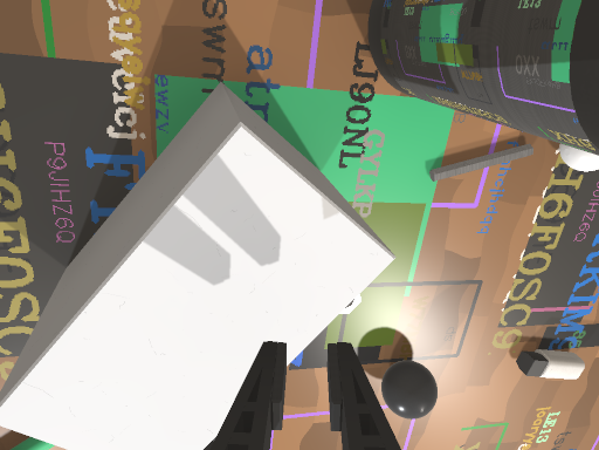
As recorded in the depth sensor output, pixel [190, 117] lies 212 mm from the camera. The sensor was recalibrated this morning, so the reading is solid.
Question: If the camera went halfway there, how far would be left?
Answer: 106 mm

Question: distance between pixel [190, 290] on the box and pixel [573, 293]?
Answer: 312 mm

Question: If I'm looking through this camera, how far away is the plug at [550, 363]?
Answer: 329 mm

